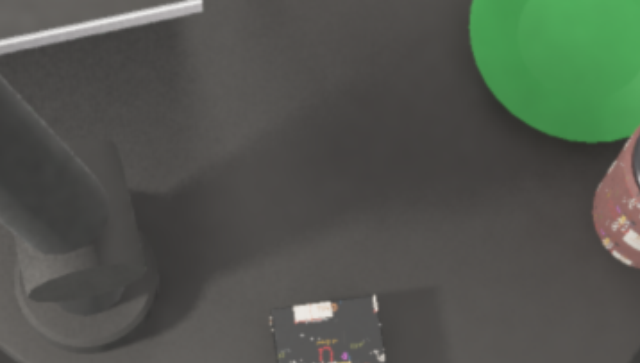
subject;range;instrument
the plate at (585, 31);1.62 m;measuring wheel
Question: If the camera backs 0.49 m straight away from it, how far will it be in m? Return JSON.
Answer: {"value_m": 2.11}

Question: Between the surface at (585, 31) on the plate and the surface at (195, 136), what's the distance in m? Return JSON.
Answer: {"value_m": 0.31}

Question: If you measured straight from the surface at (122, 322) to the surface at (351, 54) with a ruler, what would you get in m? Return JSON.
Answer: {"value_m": 0.28}

